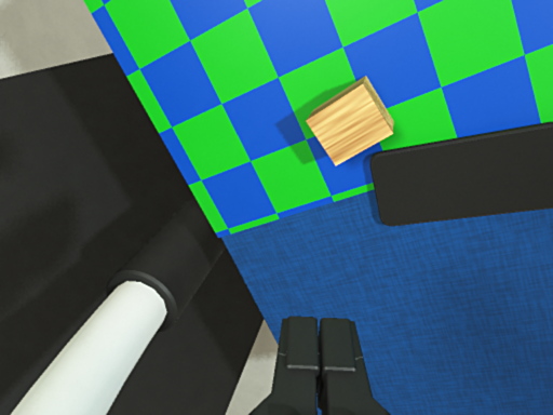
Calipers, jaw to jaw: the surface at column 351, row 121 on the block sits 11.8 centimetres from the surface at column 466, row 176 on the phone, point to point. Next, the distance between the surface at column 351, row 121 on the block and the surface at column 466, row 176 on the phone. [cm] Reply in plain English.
A straight line from the surface at column 351, row 121 on the block to the surface at column 466, row 176 on the phone would be 11.8 centimetres long.
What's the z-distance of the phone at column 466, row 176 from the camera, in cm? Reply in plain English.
Along the camera's viewing axis, the phone at column 466, row 176 is 37.4 centimetres out.
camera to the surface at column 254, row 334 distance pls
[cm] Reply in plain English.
Relative to the camera, the surface at column 254, row 334 sits at a depth of 124.1 centimetres.
